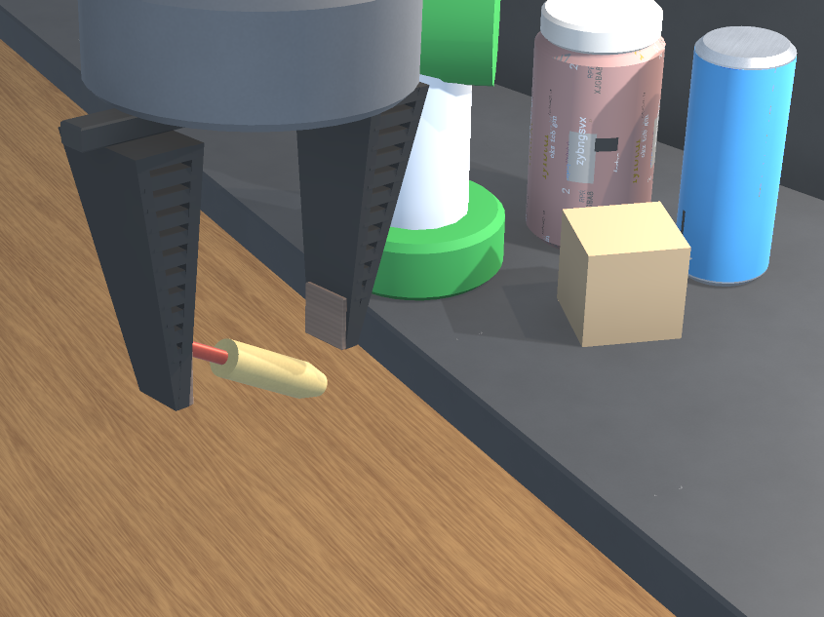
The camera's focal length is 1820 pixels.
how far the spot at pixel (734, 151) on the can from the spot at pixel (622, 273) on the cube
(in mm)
95 mm.
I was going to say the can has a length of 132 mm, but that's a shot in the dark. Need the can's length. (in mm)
140 mm.
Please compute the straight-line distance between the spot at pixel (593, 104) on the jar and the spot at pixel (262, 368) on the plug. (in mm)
553 mm.
